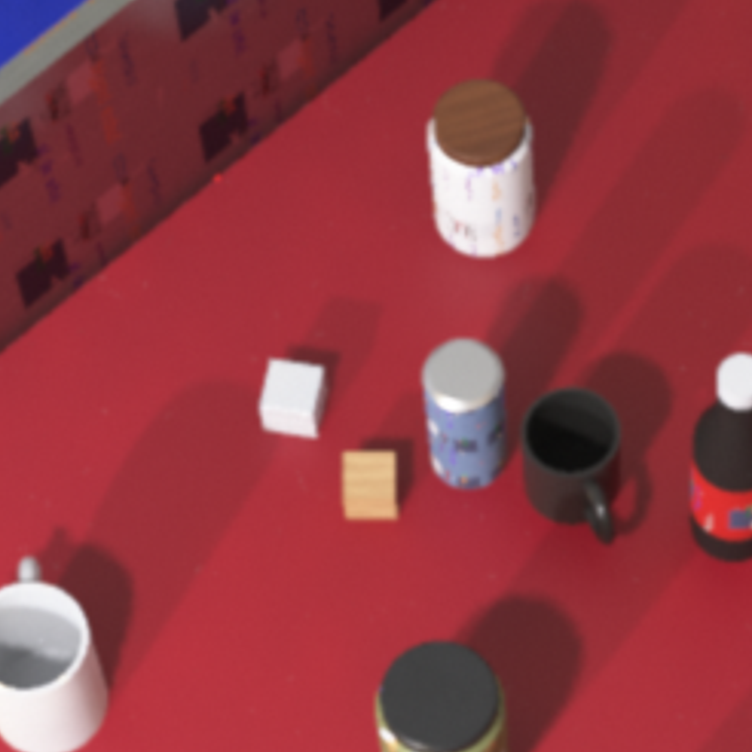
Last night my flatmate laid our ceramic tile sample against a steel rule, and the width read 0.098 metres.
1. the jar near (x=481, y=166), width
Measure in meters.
About 0.07 metres.
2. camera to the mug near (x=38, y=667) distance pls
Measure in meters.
Estimated at 2.77 metres.
